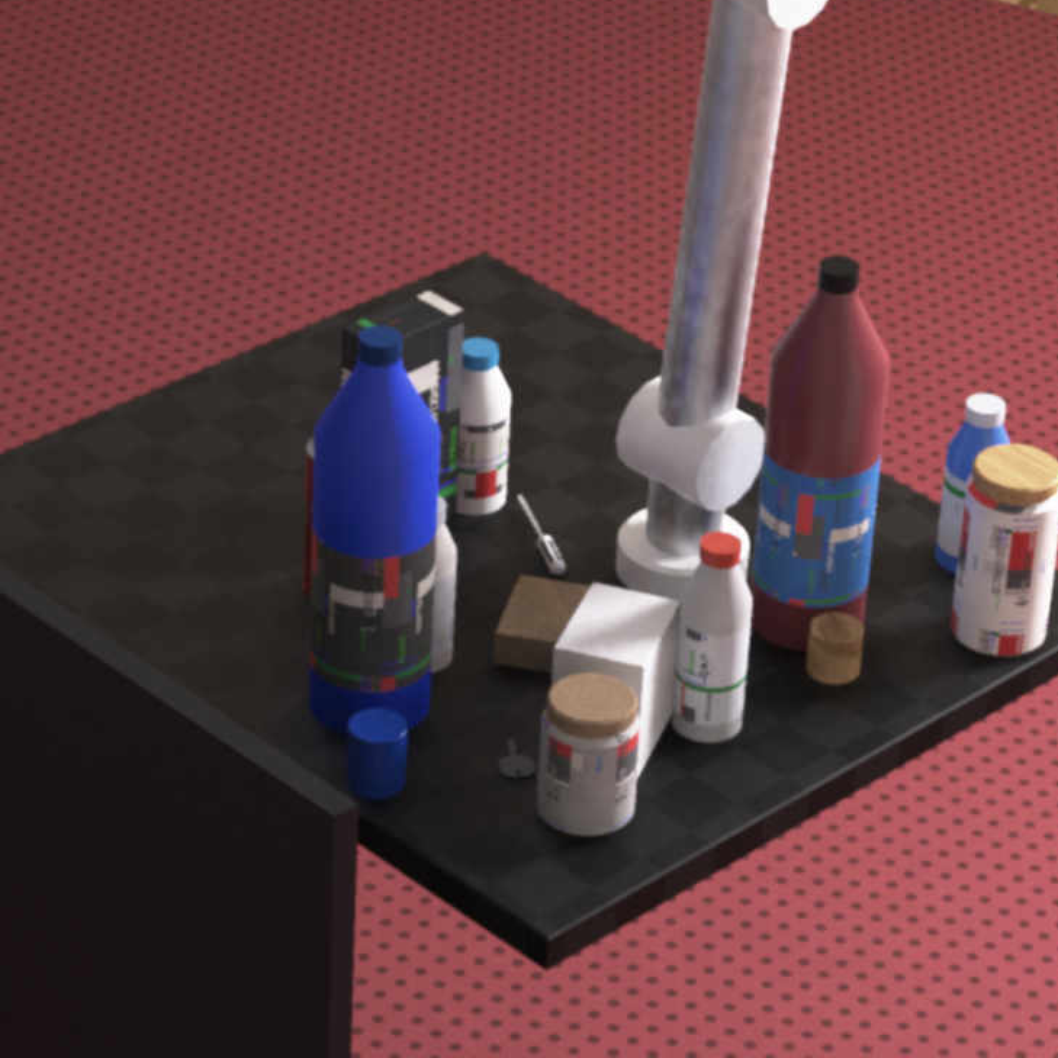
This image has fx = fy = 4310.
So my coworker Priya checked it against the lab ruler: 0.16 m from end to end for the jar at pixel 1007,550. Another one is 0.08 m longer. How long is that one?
0.24 m
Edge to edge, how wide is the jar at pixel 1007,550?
0.07 m
